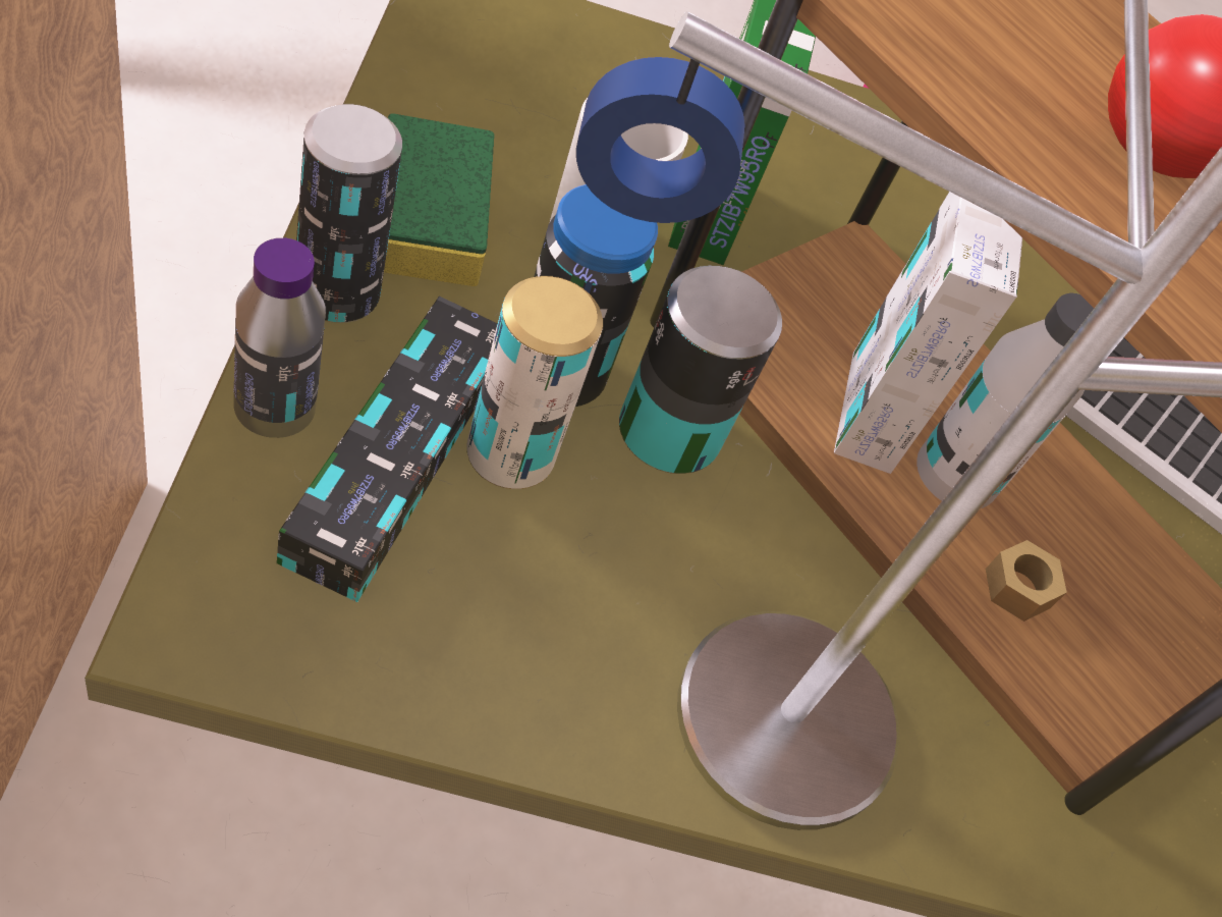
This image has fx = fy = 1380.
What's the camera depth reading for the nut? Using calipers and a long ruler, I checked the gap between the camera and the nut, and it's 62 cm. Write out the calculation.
Depth = 62.0 cm (given)
No estimate is needed, so the answer is 62.0 cm.
